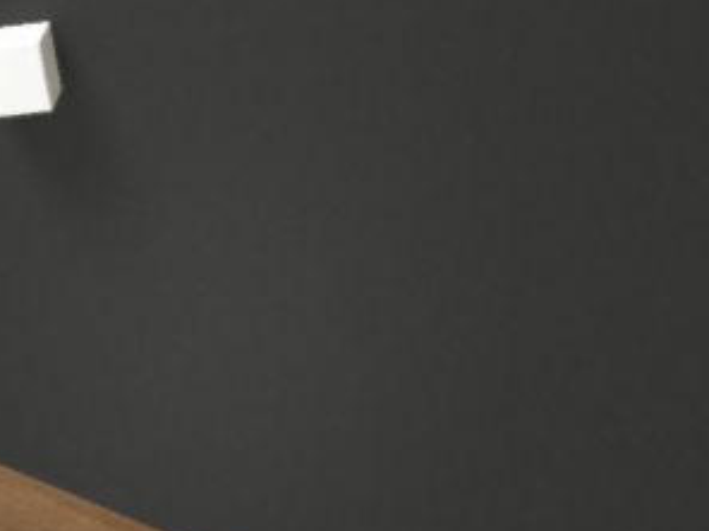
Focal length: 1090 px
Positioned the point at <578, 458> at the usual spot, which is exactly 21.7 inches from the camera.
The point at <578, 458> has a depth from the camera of 21.7 inches.
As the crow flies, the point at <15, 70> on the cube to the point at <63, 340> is 5.6 inches.
